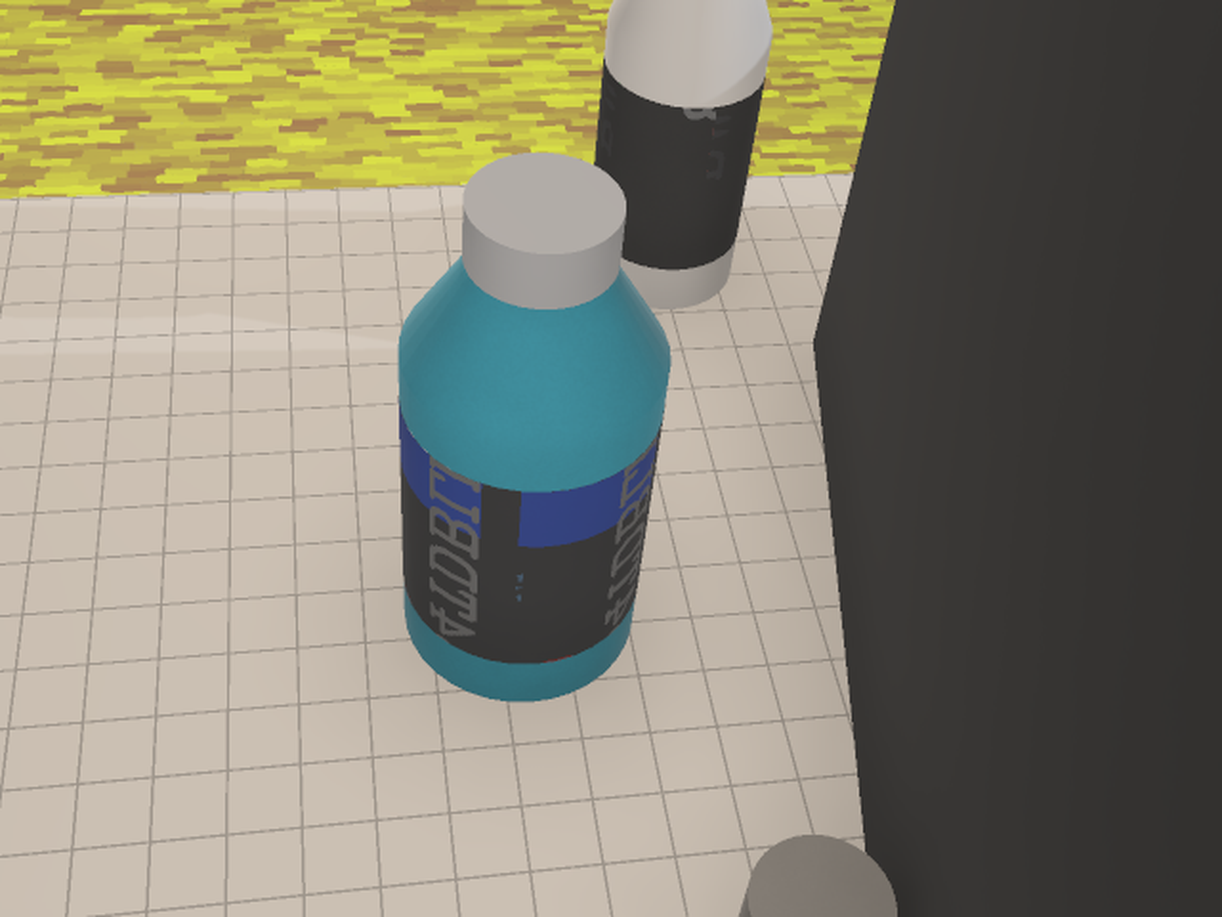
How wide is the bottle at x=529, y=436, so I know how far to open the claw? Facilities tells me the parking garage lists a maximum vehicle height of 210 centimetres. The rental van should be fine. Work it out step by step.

Distance from the camera ~ 31.0 cm
Edge pixels: (399, 408), (658, 445)
Apparent size = sqrt((658 - 399)**2 + (445 - 408)**2) = 262 px
Focal length ~ 1550 px
Physical size = distance from the camera * apparent size / focal length = 31.0 * 262 / 1550 = 5.2 cm
